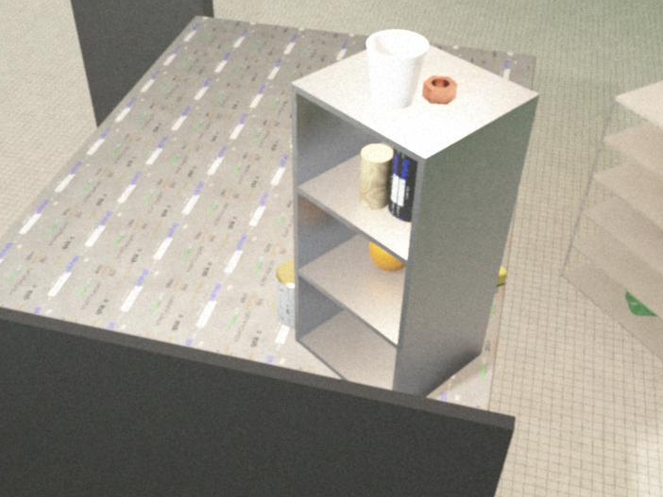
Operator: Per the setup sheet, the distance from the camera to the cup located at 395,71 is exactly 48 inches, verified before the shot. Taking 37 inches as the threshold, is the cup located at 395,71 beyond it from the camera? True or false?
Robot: true
